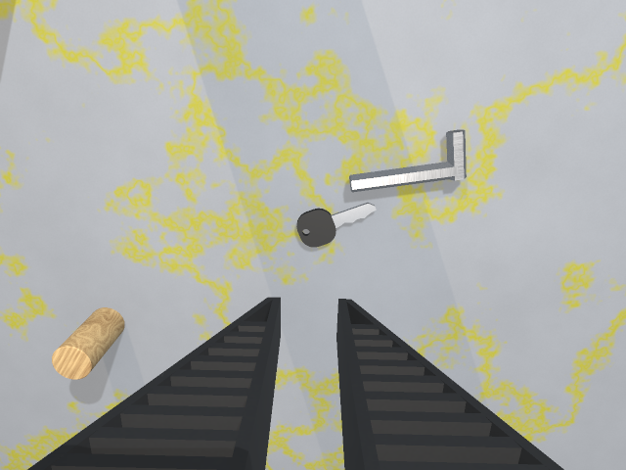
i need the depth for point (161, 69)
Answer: Approximately 213mm.
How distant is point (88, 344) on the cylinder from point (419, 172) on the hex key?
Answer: Approximately 193mm.
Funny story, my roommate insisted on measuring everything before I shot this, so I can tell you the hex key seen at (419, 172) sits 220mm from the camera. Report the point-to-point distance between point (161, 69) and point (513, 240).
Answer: Approximately 206mm.
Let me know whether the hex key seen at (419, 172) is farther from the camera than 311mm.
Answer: No.
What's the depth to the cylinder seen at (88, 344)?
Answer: Approximately 228mm.
